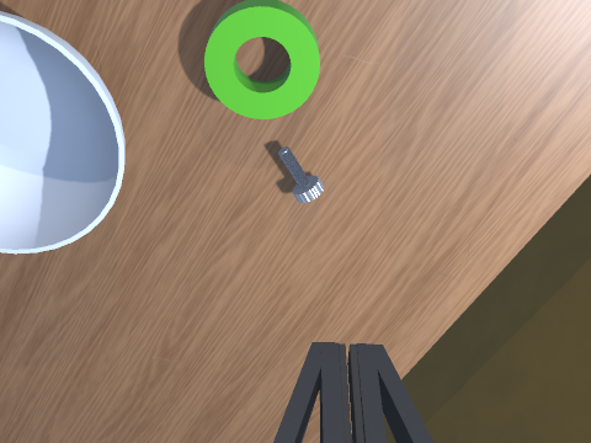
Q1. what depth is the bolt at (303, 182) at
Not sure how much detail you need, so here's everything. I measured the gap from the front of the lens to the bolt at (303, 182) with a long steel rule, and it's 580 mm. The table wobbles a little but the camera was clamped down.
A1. 580 mm

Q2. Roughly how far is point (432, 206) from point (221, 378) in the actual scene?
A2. 300 mm

